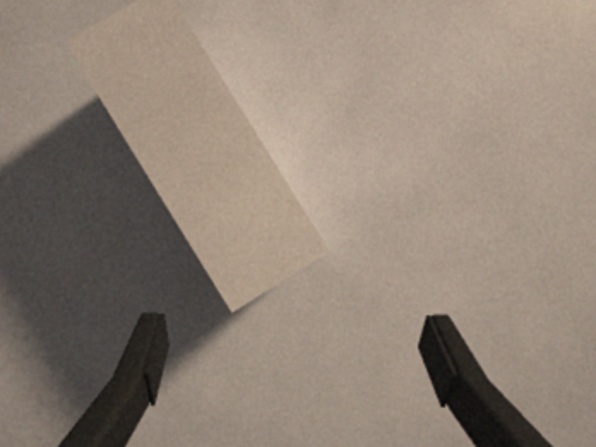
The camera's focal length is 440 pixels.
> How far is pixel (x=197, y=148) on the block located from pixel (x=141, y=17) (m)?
0.052 meters
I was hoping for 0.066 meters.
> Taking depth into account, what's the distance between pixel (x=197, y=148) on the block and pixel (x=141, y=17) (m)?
0.052 meters
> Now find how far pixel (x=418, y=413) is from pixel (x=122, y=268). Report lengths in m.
0.154 meters
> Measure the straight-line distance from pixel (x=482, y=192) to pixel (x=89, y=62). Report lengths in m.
0.181 meters
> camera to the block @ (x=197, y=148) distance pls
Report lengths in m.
0.16 meters
